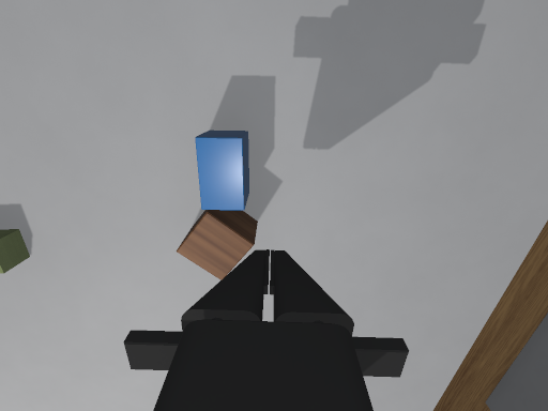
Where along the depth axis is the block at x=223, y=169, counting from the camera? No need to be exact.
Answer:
around 16 cm
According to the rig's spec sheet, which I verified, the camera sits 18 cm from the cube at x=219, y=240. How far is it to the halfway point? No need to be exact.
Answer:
9 cm
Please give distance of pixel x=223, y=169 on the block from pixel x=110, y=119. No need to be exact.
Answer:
around 10 cm
